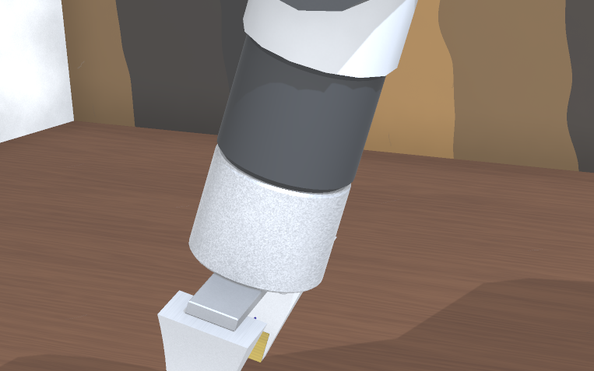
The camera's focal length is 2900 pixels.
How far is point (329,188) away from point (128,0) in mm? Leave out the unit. 1064
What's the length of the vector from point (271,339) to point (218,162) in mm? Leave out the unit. 117
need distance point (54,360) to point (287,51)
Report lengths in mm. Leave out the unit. 525
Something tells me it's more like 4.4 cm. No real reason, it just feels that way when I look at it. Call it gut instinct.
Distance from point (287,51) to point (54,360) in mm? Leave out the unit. 525
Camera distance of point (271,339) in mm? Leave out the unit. 1289
